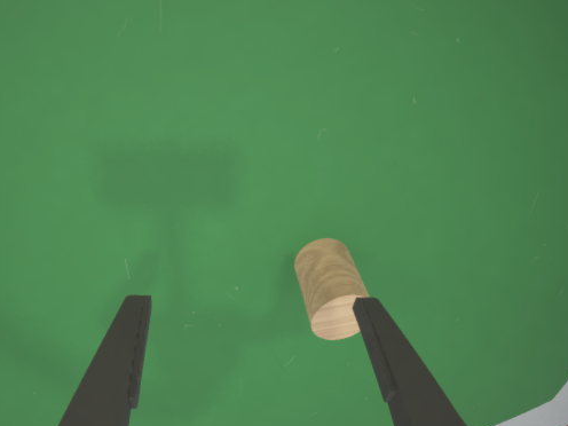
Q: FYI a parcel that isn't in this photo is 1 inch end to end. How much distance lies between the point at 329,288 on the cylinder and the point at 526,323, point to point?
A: I'd say 11 inches.
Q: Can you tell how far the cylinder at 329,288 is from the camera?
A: Maybe 7.7 inches.
